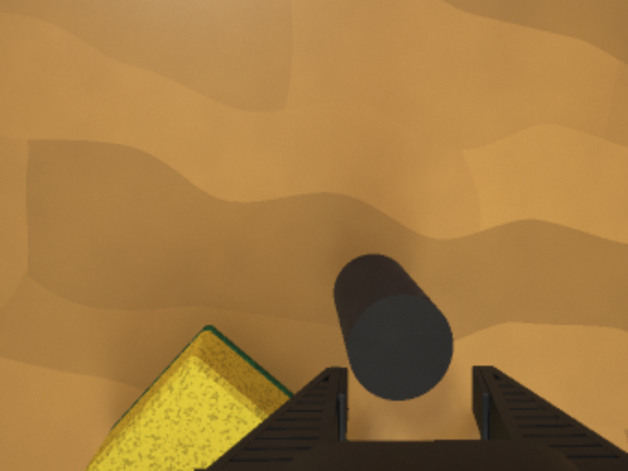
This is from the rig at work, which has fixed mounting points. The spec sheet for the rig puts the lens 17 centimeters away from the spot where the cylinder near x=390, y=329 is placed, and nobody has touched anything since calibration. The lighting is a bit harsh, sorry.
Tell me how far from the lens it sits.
17 centimeters
